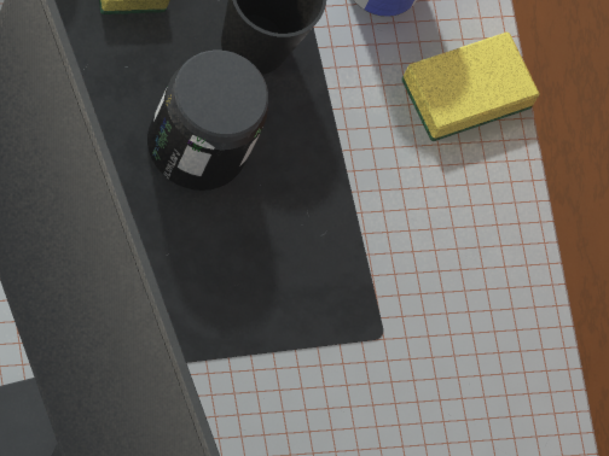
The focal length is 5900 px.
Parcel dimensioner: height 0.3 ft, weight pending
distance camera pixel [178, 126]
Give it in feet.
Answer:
16
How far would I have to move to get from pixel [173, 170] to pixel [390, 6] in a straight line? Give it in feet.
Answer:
0.8
